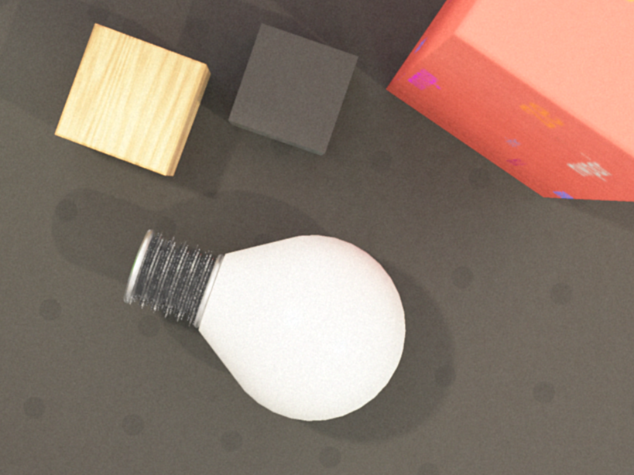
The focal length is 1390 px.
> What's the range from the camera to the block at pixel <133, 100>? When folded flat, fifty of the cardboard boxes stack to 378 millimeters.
437 millimeters.
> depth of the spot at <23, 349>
476 millimeters.
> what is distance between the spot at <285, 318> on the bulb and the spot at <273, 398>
28 millimeters.
